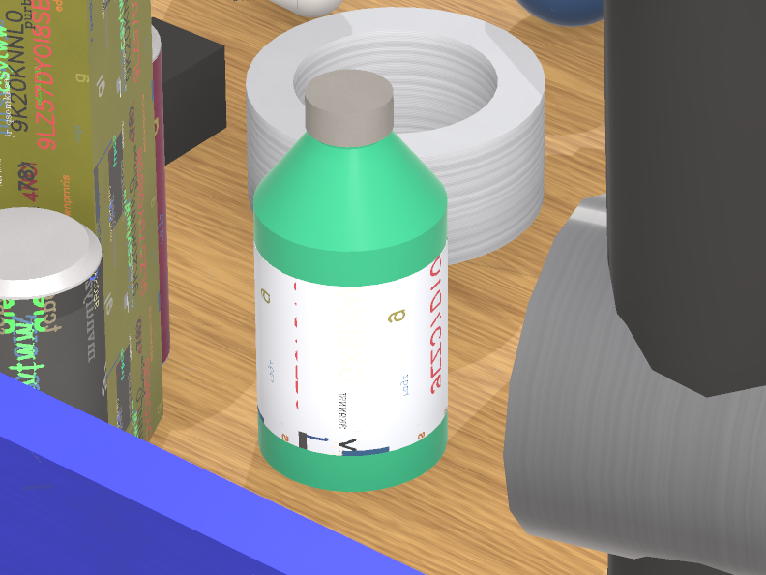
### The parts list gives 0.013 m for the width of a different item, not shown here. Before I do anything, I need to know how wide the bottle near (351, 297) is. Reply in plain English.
Width-wise, the bottle near (351, 297) comes in at 0.07 m.

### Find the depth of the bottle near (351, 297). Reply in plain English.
The bottle near (351, 297) sits 1.96 m from the camera.

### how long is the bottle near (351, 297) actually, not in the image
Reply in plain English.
The overall length of the bottle near (351, 297) works out to 0.15 m.

